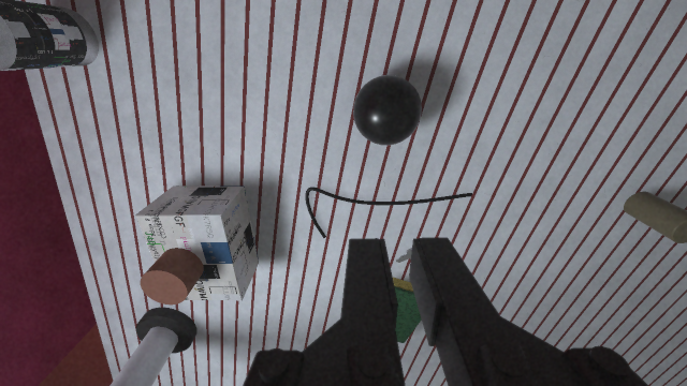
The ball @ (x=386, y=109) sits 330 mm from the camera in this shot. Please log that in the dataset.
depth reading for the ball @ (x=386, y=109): 330 mm
